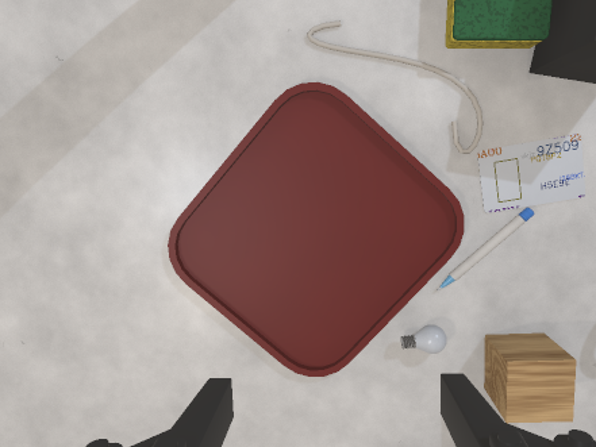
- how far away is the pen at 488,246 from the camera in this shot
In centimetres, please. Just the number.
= 34.5
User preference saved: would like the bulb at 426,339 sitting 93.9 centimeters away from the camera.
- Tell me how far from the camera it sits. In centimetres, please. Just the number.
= 34.8
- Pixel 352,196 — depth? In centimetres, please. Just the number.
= 35.7
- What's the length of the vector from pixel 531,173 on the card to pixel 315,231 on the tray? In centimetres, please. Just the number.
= 19.1
